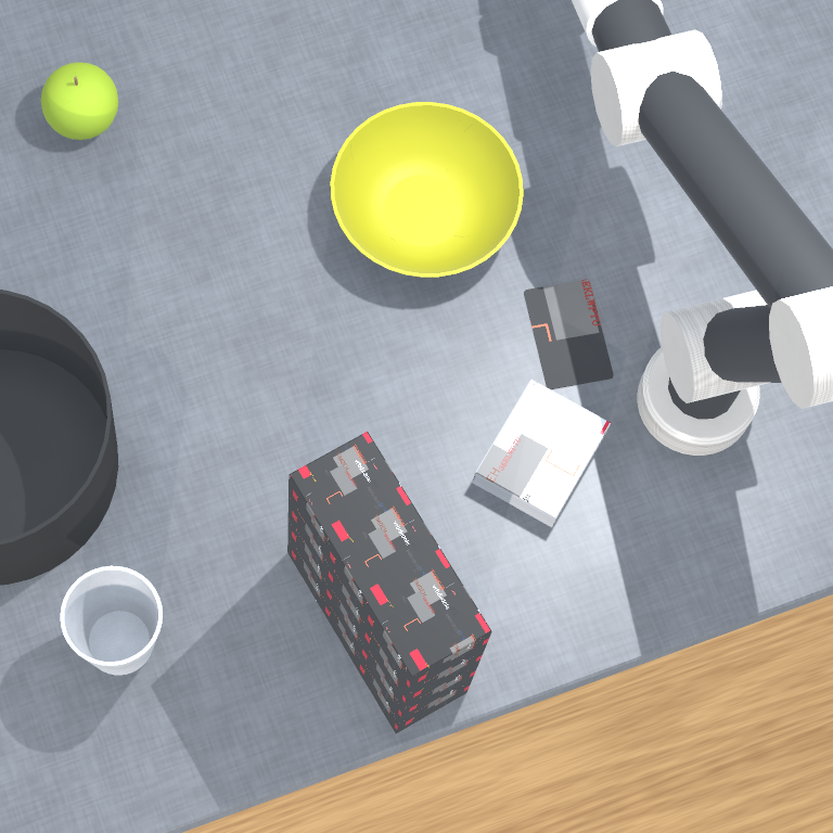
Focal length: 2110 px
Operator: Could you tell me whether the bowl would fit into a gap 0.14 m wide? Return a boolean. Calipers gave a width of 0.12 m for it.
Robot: true
